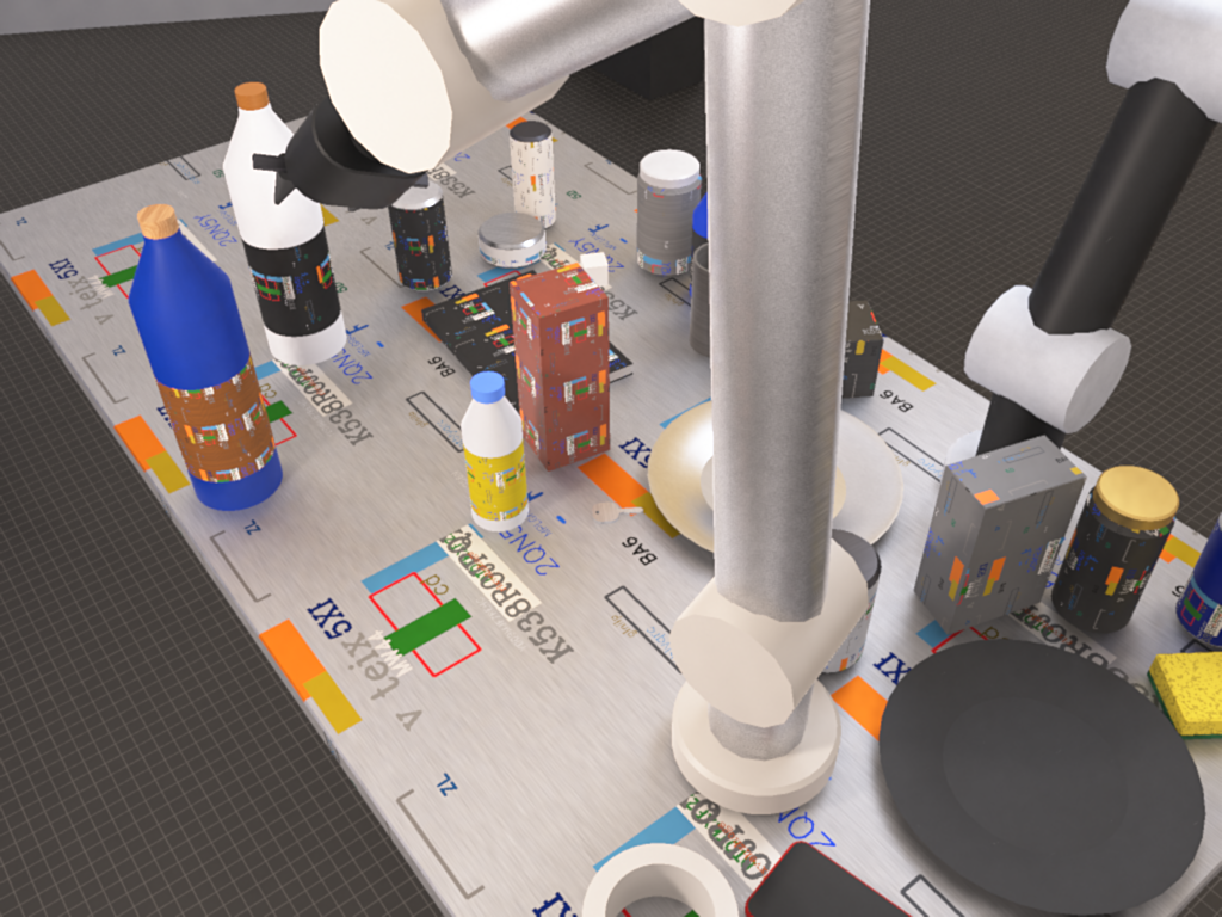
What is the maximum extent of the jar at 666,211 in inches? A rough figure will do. 6in
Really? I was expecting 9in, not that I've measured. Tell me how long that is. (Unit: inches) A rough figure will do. 6in
